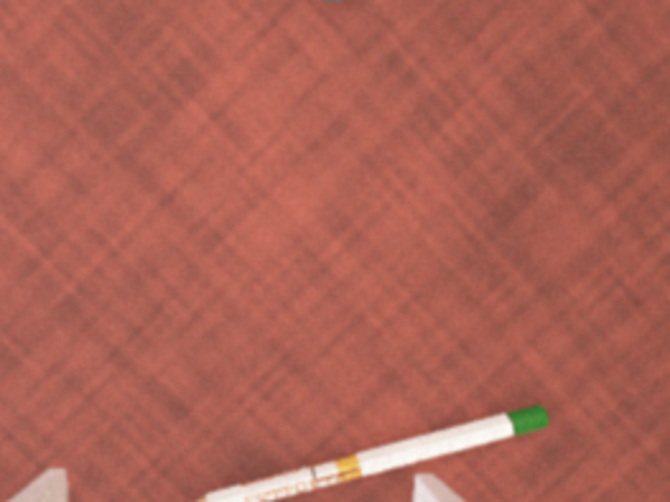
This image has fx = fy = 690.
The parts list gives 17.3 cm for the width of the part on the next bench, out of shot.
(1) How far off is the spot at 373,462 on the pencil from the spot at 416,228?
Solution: That's roughly 8.1 cm.
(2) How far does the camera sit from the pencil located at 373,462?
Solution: Looks like 23.4 cm.
